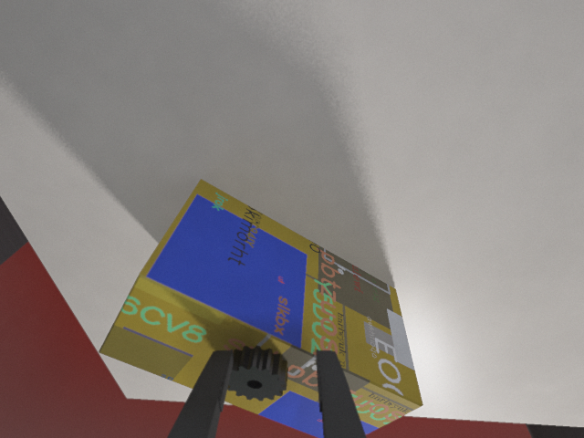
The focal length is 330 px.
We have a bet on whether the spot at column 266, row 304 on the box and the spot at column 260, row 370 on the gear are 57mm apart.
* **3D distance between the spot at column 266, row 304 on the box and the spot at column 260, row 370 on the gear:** 28mm
